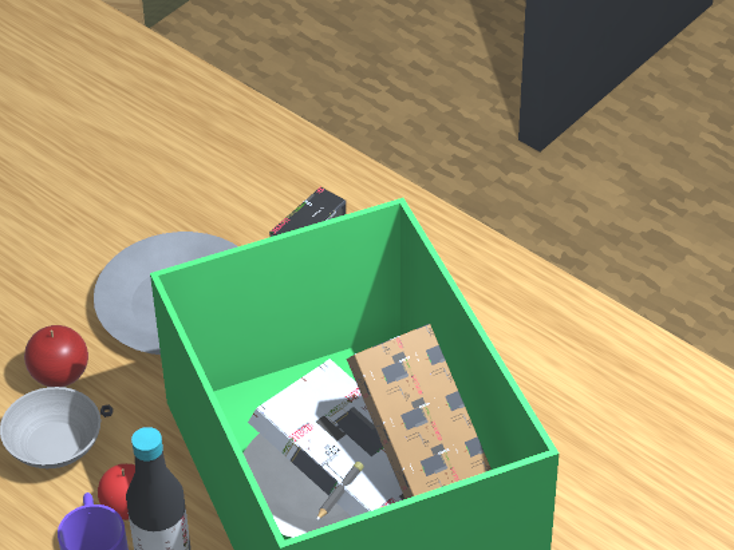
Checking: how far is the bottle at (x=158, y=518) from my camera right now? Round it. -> roughly 2.1m
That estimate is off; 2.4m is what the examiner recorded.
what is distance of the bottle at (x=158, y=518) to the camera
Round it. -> 2.4m
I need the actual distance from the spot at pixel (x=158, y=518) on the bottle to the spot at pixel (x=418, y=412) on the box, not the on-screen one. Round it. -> roughly 0.3m
